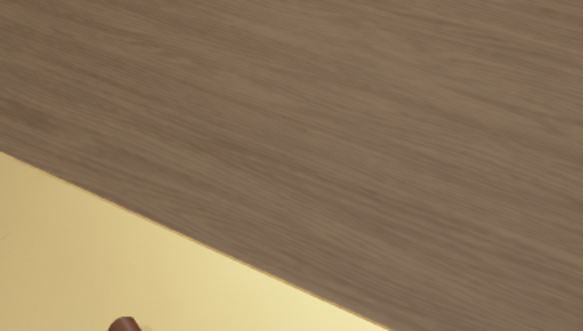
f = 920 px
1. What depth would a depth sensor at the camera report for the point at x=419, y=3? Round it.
52 in
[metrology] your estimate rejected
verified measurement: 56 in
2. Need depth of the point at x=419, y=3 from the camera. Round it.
56 in
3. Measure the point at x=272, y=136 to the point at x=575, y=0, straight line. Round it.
20 in
